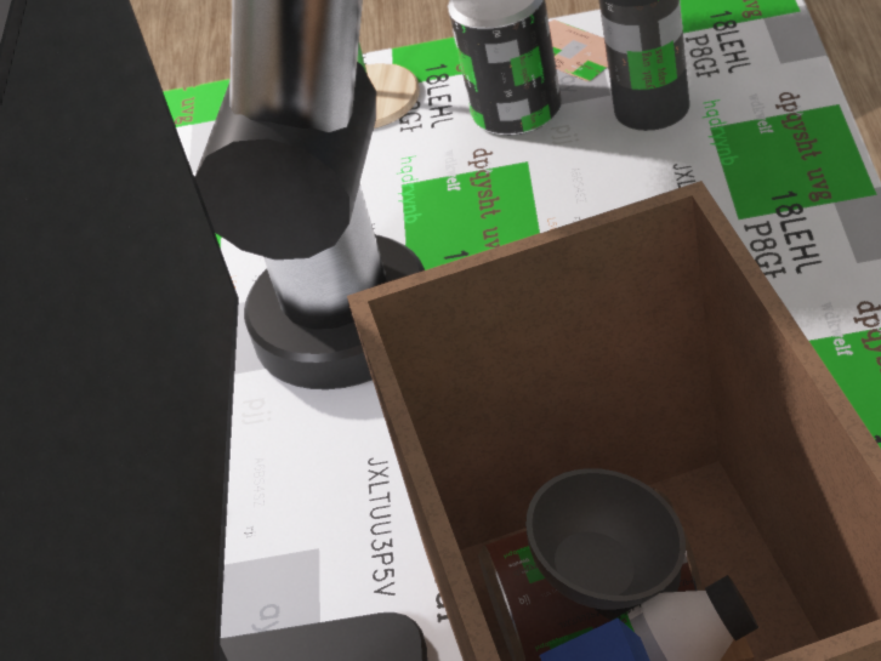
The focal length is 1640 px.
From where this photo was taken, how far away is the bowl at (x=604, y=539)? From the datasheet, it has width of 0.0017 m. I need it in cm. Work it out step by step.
0.0017 m can't be right, so I'll go by the picture.
Physical size: about 8.3 cm
Opposite edges: (547, 482), (658, 593)
Size in the image = sqrt((658 - 547)^2 + (593 - 482)^2) = 157 px
Depth = focal length * physical size / size in the image = 1640 * 8.3 / 157 = 86.7 cm
